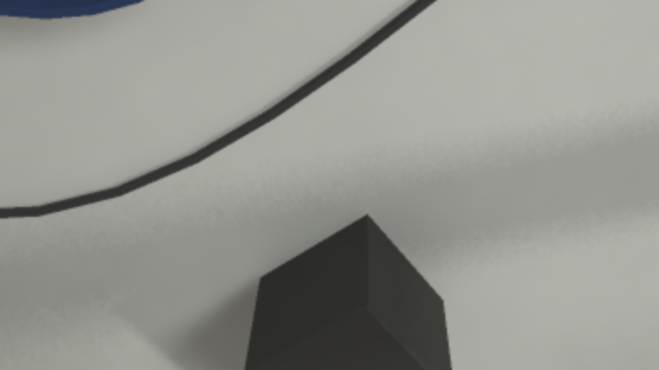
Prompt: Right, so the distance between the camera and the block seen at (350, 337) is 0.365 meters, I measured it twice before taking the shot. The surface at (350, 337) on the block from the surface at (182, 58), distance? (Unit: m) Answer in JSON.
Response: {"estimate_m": 0.148}

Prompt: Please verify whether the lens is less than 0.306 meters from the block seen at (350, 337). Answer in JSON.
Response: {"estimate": false}

